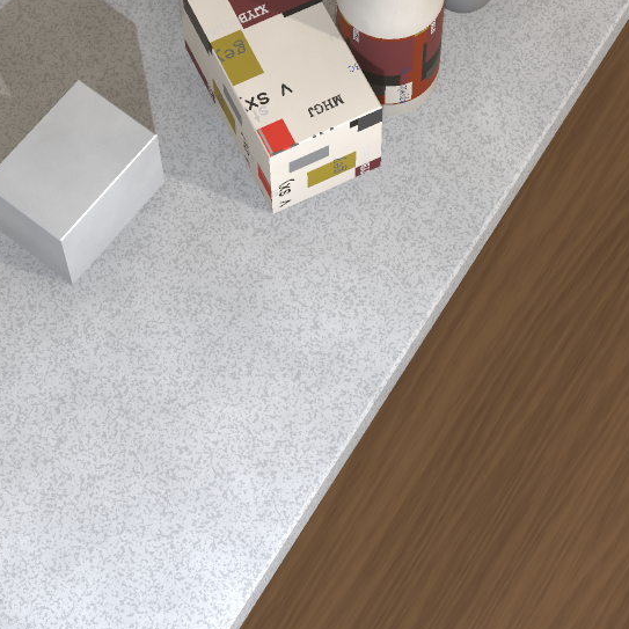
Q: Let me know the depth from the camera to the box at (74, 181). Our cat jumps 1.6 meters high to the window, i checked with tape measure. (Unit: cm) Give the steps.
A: Real size ≈ 10.0 cm
Opposite edges: (18, 243), (130, 117)
Size in pixels = √((130 − 18)² + (243 − 117)²) = 169 px
Focal length ≈ 2340 px
Depth = focal length × real size ÷ size in pixels = 2340 × 10.0 ÷ 169 = 138.5 cm
